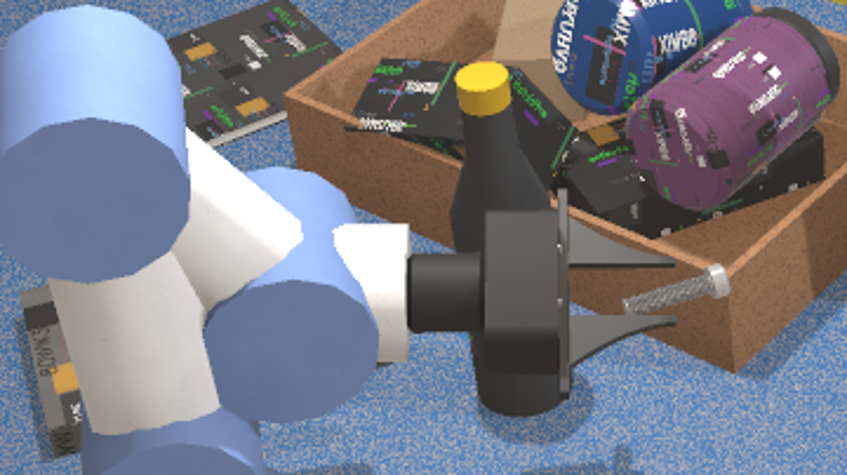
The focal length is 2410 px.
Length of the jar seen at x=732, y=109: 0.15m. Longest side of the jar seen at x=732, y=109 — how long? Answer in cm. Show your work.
True size ~ 15.0 cm (given)
There's nothing to calculate: the length is 15.0 cm.
